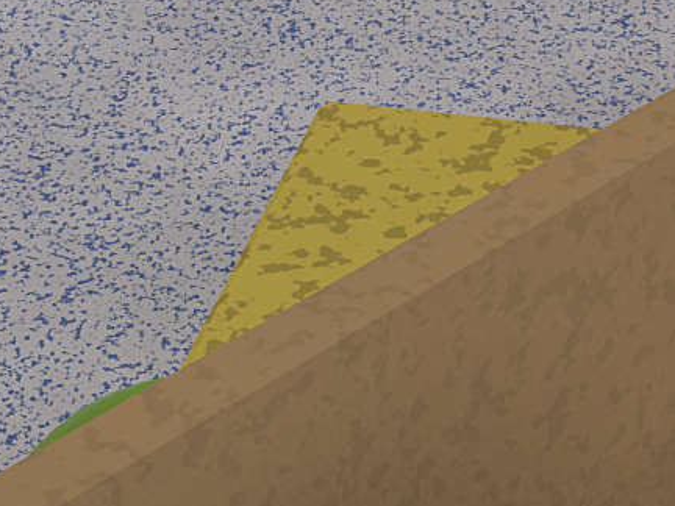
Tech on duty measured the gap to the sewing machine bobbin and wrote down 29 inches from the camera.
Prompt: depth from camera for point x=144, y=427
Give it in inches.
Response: 9.6 inches

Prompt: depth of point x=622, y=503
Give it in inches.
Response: 12 inches

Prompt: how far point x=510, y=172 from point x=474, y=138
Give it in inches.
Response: 0.5 inches

